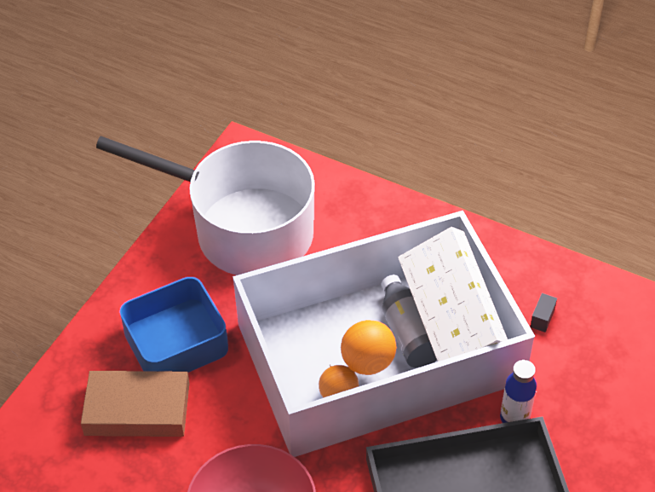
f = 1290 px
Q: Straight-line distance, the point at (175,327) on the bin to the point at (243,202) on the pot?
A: Straight line: 0.28 metres.
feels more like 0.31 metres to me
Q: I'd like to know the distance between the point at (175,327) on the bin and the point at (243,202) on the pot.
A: My estimate is 0.28 metres.
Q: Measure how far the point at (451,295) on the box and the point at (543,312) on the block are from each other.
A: I'd say 0.19 metres.
